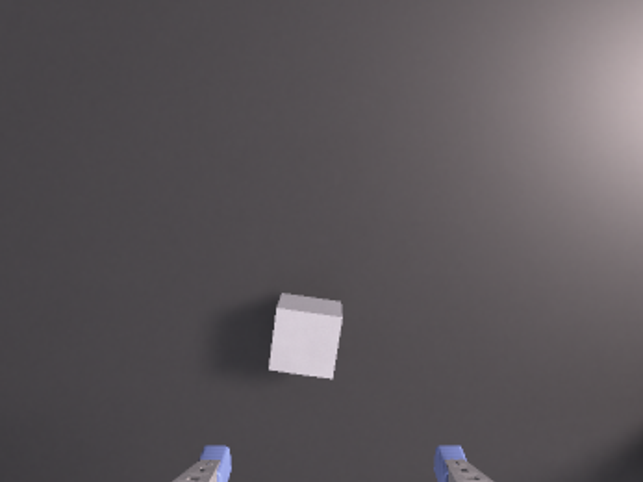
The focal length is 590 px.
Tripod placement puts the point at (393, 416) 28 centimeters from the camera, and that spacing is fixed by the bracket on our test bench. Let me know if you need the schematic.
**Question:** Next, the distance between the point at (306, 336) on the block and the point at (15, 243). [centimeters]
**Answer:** about 15.5 centimeters

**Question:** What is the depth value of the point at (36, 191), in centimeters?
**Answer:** about 26.7 centimeters

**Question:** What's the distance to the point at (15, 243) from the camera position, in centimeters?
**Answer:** about 27 centimeters

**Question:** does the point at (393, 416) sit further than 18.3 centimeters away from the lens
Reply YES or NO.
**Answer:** YES

